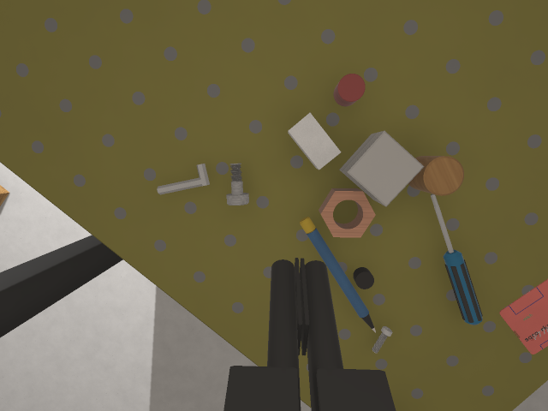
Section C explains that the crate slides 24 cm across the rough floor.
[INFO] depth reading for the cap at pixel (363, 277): 27.5 cm
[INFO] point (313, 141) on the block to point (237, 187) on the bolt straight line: 7.4 cm
